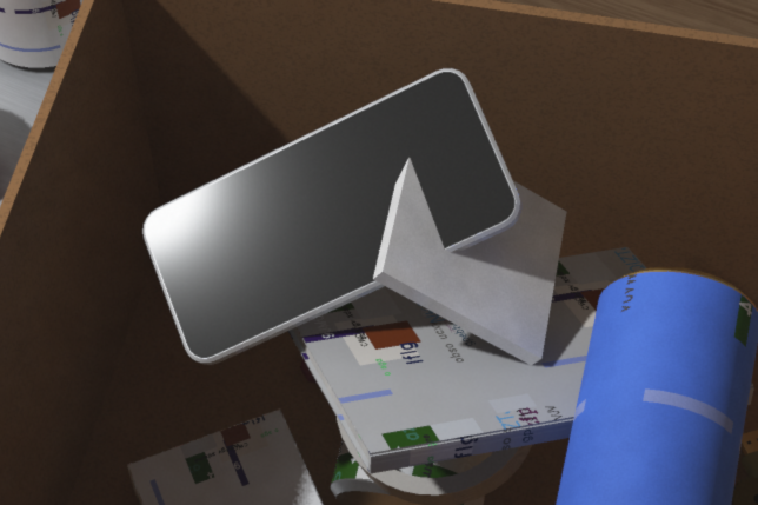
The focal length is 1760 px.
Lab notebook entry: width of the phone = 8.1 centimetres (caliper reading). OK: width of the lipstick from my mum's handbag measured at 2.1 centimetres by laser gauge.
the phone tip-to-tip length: 16.6 centimetres
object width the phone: 8.1 centimetres
